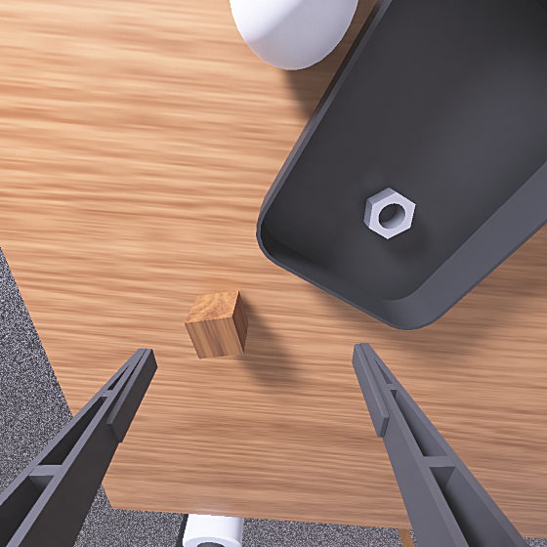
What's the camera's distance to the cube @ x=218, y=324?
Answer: ~19.4 cm
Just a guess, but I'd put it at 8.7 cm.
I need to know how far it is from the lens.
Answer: ~19.4 cm
